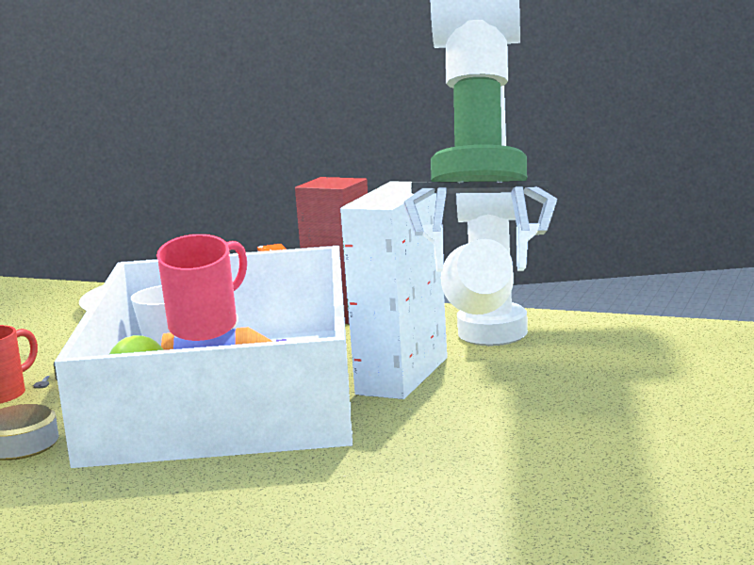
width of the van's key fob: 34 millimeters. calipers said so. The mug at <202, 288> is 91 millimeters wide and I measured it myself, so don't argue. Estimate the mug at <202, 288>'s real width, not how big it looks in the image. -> 91 millimeters
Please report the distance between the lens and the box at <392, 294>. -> around 1347 millimeters
